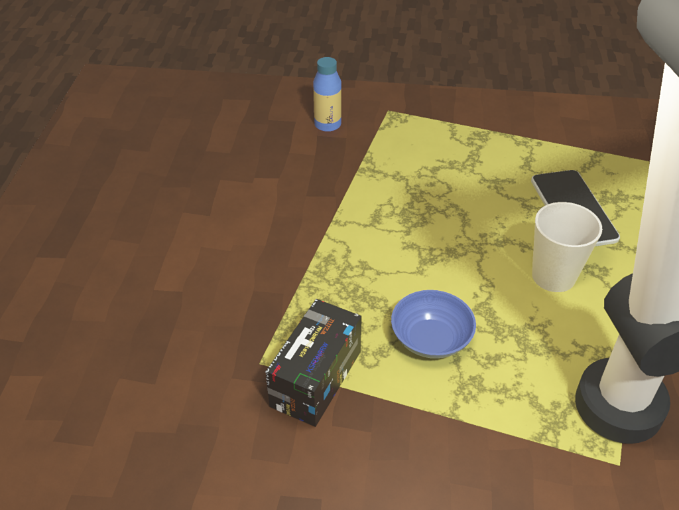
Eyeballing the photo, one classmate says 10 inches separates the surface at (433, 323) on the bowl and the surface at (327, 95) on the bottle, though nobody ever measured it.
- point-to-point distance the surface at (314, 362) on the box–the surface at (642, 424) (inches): 14
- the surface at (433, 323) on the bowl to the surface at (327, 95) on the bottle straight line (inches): 17
